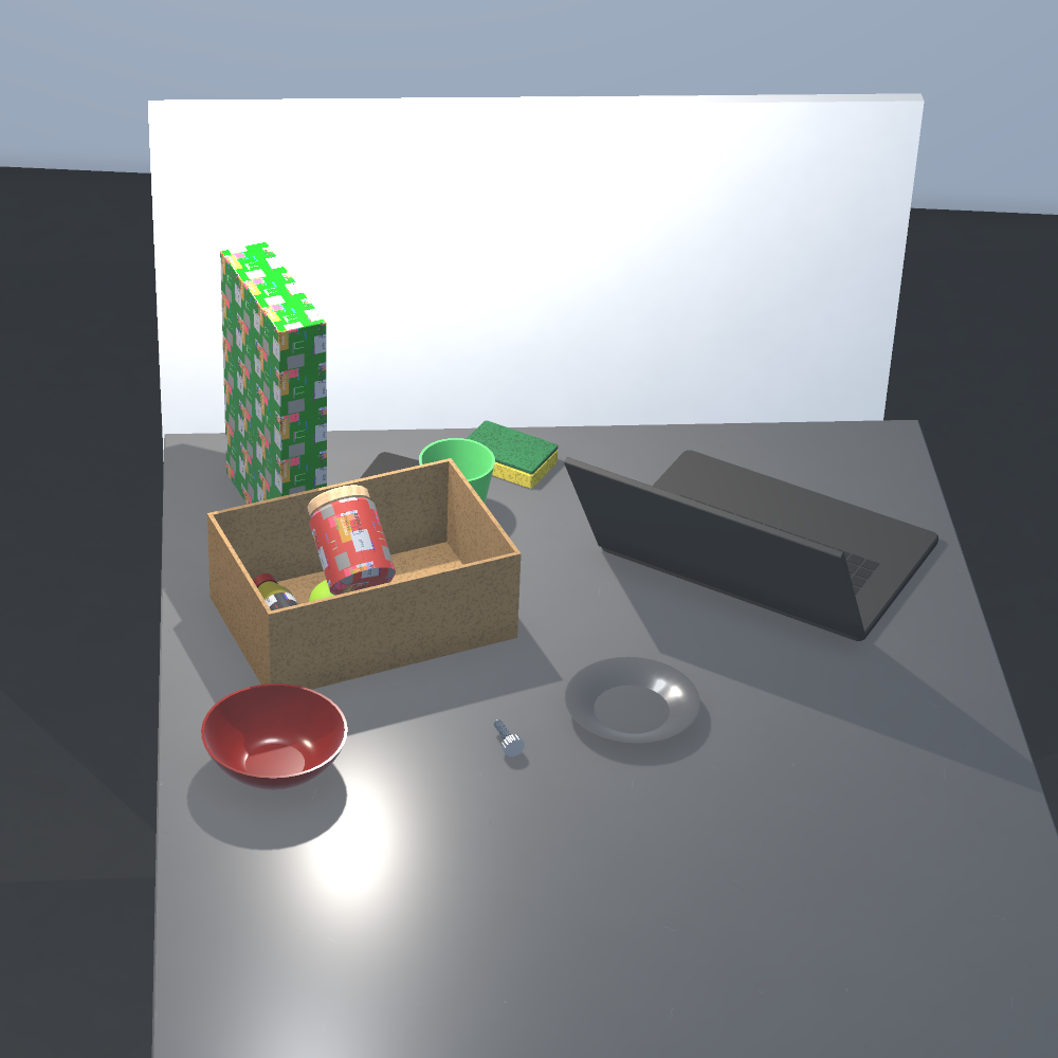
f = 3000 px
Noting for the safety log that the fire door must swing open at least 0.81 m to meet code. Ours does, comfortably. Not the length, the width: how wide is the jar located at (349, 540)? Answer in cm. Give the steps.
Distance ≈ 334.9 cm
Edge pixels: (317, 549), (382, 529)
Size in the image = √((382 - 317)² + (549 - 529)²) = 68 px
True size = distance × size in the image / focal length = 334.9 × 68 / 3000 = 7.6 cm
